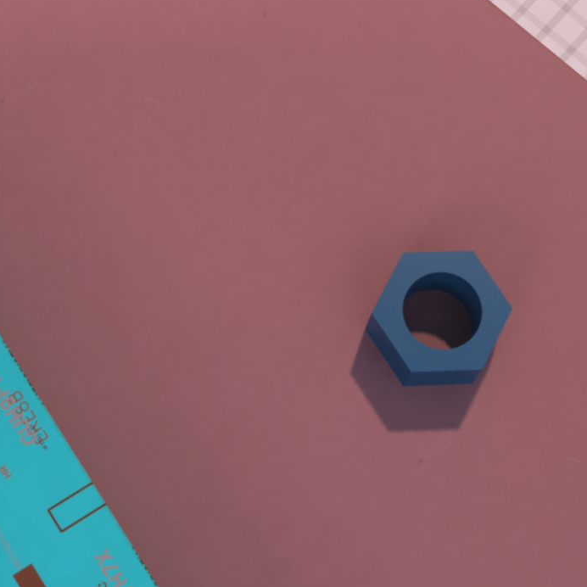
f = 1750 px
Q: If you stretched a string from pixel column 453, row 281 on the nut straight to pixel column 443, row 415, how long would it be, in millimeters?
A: 43
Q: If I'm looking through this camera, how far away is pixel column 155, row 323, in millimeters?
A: 559
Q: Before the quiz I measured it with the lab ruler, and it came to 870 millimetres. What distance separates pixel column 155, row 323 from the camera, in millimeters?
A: 870
